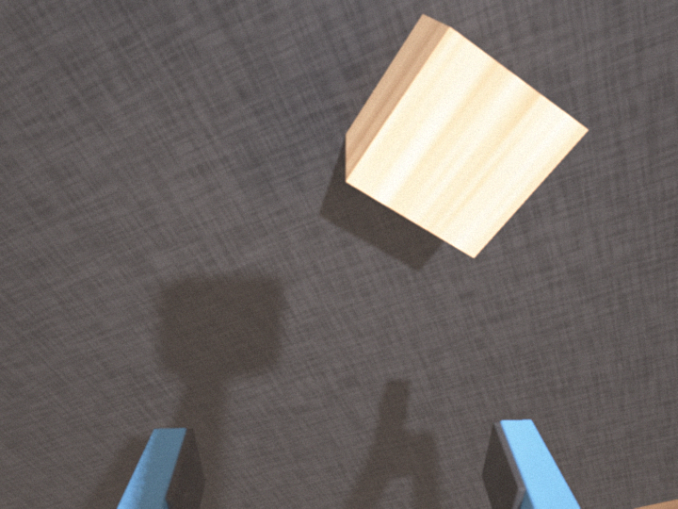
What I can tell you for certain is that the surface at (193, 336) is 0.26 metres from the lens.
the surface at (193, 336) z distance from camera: 0.26 metres.
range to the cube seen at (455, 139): 0.149 metres.
